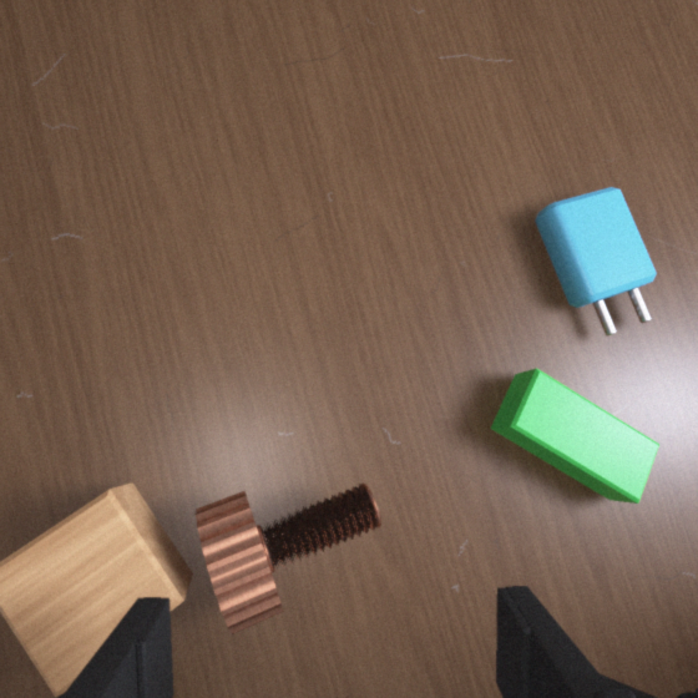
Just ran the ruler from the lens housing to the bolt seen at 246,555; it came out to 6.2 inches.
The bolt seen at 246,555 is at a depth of 6.2 inches.
